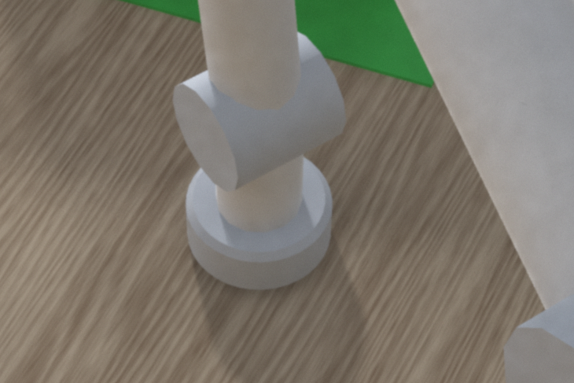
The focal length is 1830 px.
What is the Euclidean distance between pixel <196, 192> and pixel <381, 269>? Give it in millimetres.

114 mm

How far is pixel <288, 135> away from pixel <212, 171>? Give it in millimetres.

50 mm

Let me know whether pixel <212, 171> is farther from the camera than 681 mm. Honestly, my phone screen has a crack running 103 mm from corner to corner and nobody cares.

yes

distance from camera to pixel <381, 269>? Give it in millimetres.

1035 mm

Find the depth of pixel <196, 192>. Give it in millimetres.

1022 mm

